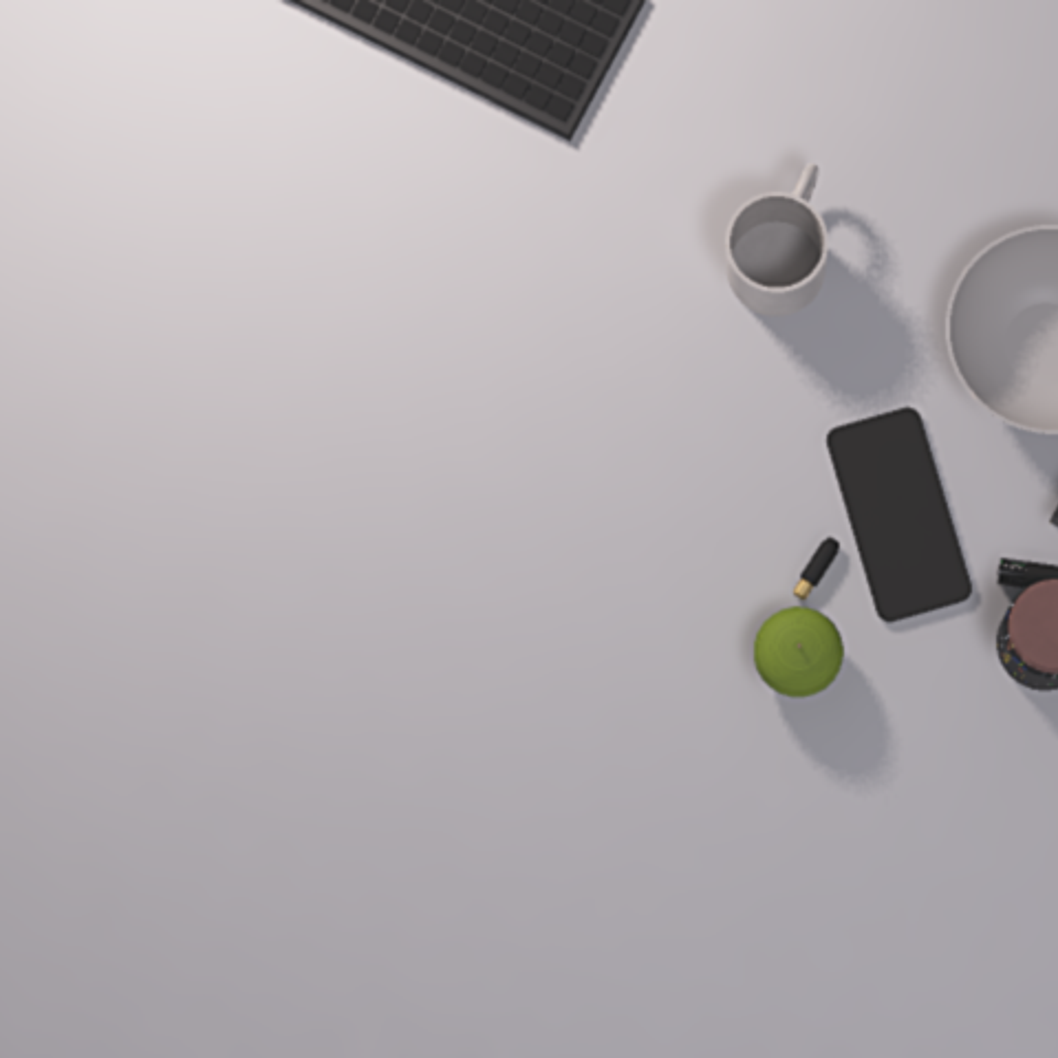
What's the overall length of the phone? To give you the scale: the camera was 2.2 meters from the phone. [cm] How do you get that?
Distance from the camera = 220.0 cm (given)
Endpoints: (870, 416), (927, 611)
Span in the image = √((927 − 870)² + (611 − 416)²) = 203 px
Focal length ≈ 3560 px
Real span = distance from the camera × span in the image / focal length = 220.0 × 203 / 3560 = 12.5 cm
